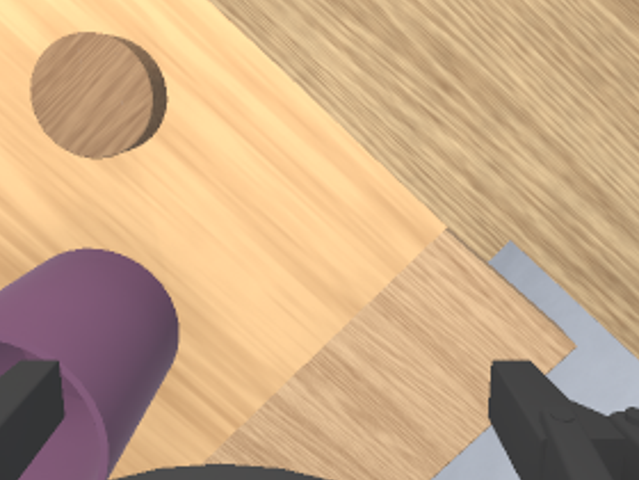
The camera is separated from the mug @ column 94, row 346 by 22 cm.
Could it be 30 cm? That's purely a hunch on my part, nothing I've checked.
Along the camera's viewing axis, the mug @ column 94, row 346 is 22 cm out.
